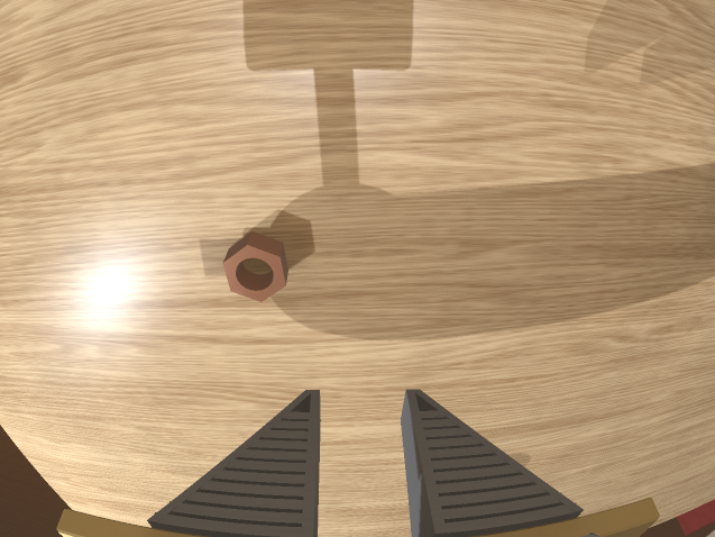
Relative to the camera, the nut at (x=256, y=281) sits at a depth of 19.1 cm.
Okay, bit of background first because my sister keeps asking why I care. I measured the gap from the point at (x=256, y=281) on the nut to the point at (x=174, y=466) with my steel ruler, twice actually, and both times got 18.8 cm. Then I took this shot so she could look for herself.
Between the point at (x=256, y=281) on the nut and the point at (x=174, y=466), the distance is 18.8 cm.
